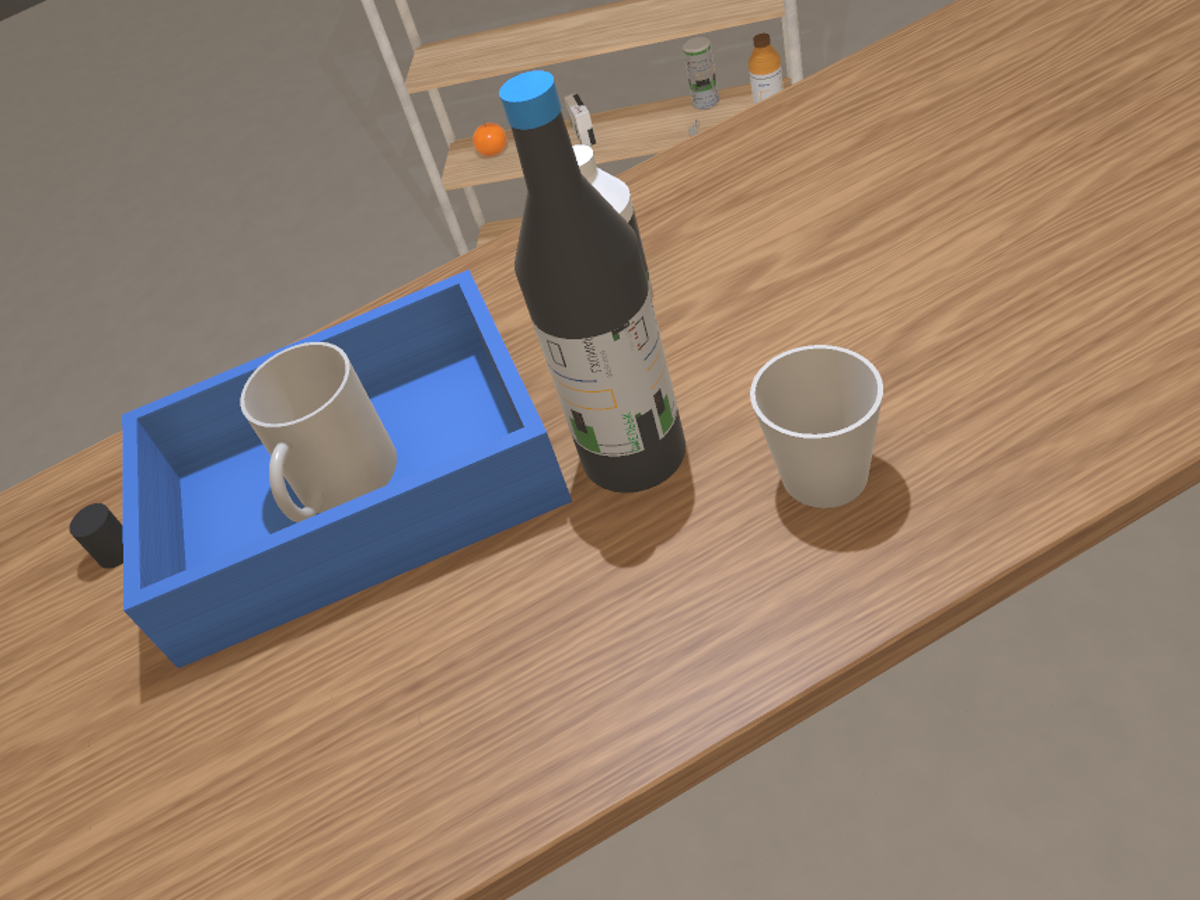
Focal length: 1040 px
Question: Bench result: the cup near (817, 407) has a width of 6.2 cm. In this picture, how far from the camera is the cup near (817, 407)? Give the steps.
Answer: Real size = 6.2 cm (from the question)
Edges: (756, 414), (874, 435)
Apparent size = √((874 - 756)² + (435 - 414)²) = 120 px
Depth = focal length × real size / apparent size = 1040 × 6.2 / 120 = 53.7 cm
